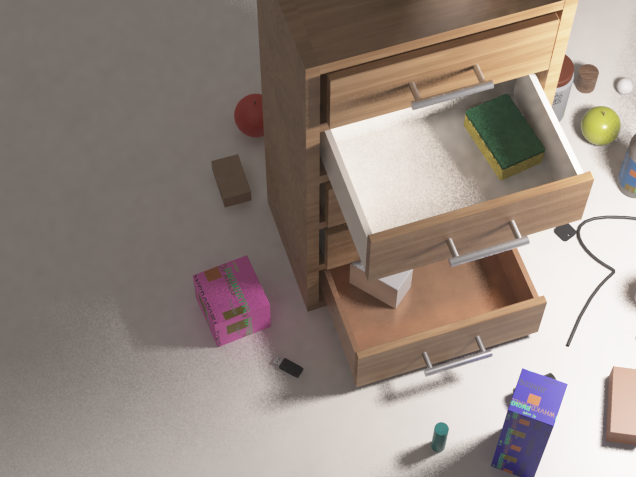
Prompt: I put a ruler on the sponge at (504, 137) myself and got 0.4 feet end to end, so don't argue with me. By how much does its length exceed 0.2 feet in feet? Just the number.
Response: 0.2

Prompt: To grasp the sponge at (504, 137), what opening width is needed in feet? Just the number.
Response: 0.3

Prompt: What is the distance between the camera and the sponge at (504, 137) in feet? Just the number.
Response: 7.3

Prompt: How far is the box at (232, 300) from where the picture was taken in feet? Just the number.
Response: 8.3

